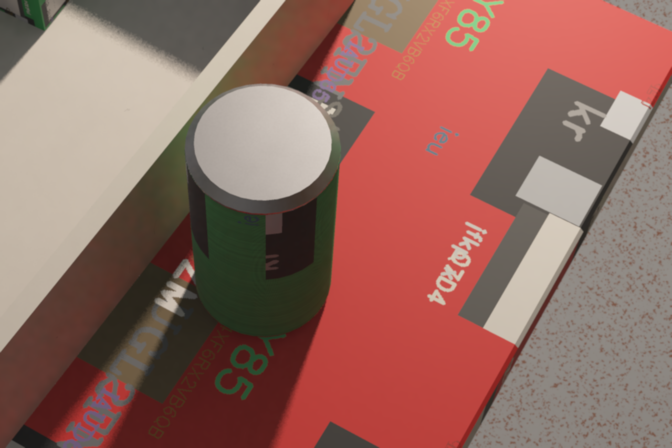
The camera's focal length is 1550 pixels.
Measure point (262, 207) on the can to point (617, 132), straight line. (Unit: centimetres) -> 25 cm
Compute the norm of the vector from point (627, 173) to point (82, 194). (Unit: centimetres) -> 95.9 cm
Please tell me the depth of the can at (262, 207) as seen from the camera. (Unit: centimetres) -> 64 cm
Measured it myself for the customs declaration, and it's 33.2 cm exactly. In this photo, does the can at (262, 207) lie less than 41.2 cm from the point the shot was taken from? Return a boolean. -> True
